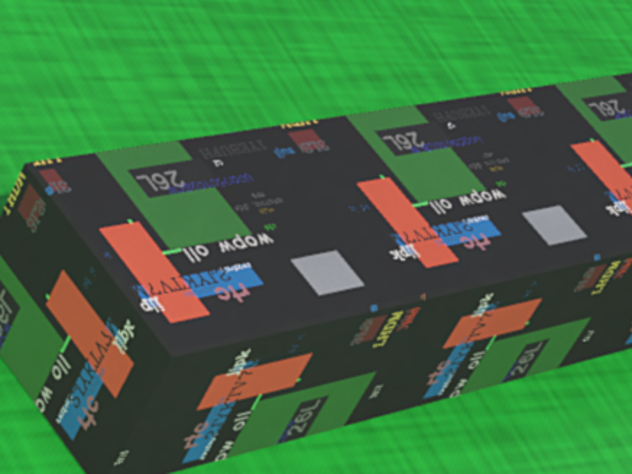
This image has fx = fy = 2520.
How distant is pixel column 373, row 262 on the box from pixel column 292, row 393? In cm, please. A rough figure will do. 3 centimetres
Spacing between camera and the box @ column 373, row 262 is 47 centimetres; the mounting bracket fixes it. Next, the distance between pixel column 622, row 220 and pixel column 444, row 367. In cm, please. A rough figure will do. 5 centimetres
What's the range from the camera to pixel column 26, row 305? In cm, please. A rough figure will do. 46 centimetres
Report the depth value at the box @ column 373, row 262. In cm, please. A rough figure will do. 47 centimetres
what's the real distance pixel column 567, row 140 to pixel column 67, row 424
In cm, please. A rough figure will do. 13 centimetres
